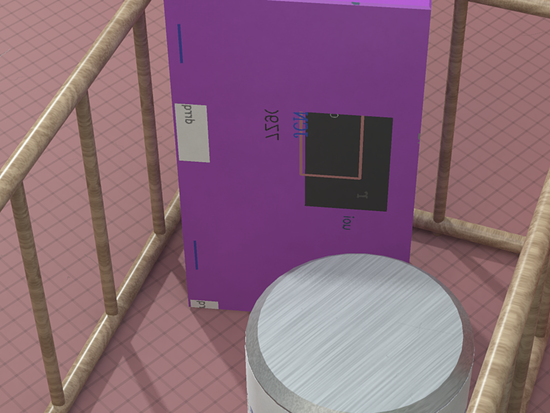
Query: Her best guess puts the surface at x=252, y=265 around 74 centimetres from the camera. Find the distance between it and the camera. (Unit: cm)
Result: 57.7 centimetres
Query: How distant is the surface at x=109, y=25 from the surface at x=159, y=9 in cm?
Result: 23.5 centimetres
